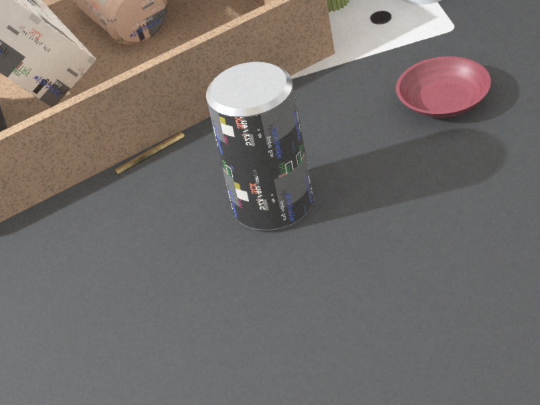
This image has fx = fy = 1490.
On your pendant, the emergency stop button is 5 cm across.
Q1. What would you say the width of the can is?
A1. Just about 6.5 cm.

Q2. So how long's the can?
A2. It measures roughly 13.3 cm.

